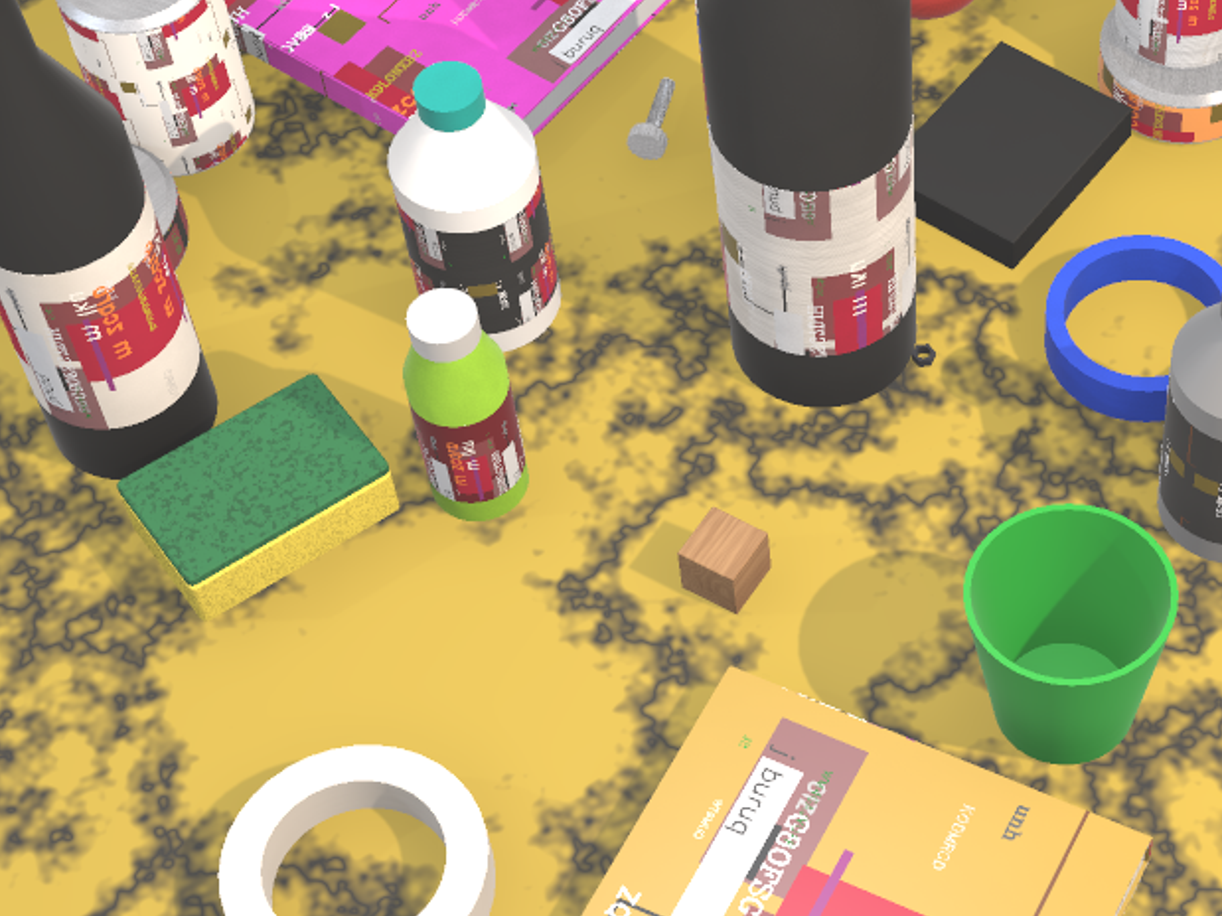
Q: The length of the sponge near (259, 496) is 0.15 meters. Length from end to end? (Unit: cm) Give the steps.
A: True span ≈ 15.0 cm (as stated)
No estimate is needed, so the answer is 15.0 cm.
